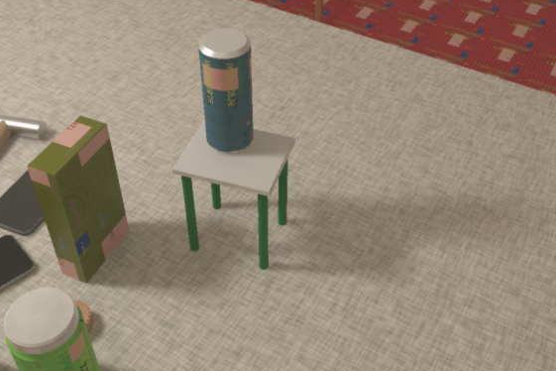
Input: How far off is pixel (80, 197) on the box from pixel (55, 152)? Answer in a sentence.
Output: Measured in 3D, the distance from pixel (80, 197) on the box to pixel (55, 152) is 60 millimetres.
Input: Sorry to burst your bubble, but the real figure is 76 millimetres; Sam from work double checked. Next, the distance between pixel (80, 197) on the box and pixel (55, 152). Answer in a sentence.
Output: Going straight from pixel (80, 197) on the box to pixel (55, 152) covers 76 millimetres.
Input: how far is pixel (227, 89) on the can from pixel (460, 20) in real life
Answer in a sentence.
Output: From pixel (227, 89) on the can to pixel (460, 20) it is 2616 millimetres.
